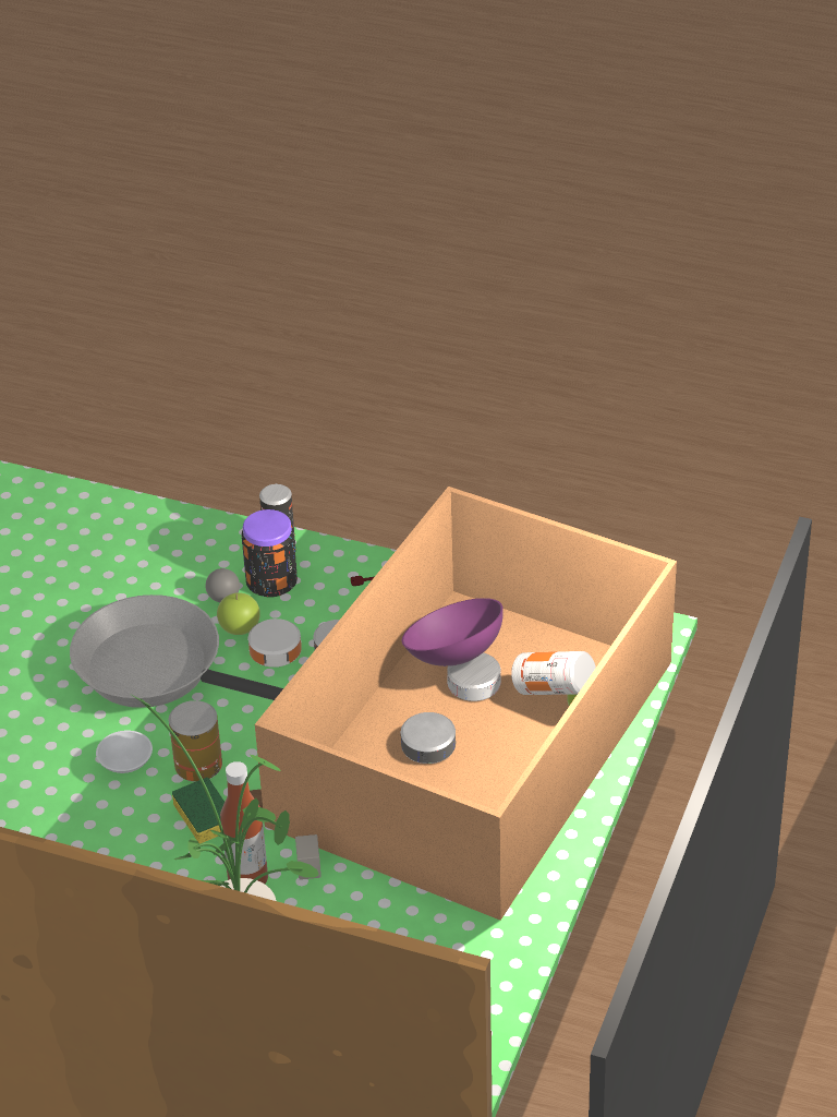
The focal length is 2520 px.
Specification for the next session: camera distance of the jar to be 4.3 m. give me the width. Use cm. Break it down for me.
Distance from the camera: about 414.2 cm
Endpoints: (243, 555), (295, 551)
Span in the image = sqrt((295 - 243)^2 + (555 - 551)^2) = 52 px
True span = distance from the camera * span in the image / focal length = 414.2 * 52 / 2520 = 8.5 cm
